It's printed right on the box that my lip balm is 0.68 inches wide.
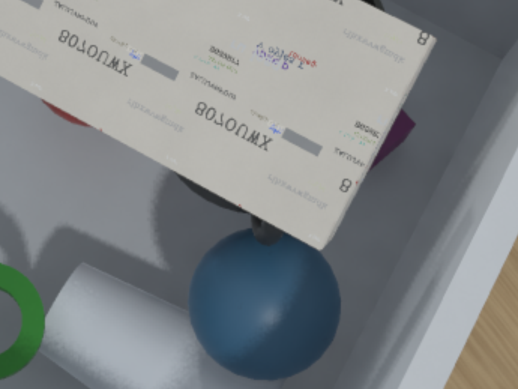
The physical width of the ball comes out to 2.5 inches.
